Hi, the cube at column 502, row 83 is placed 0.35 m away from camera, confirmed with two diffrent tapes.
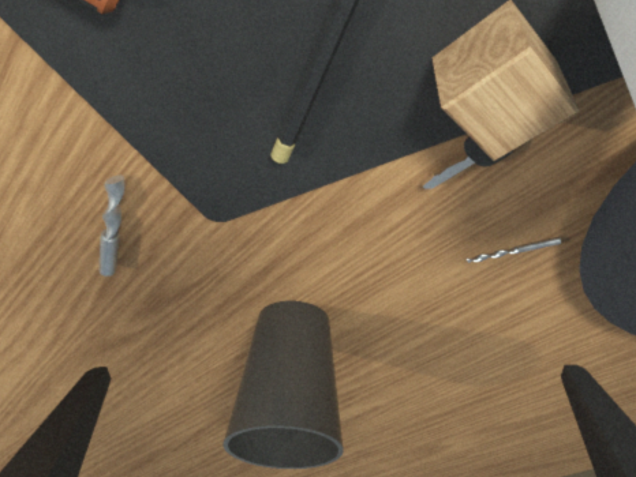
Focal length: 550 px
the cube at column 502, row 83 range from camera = 0.35 m.
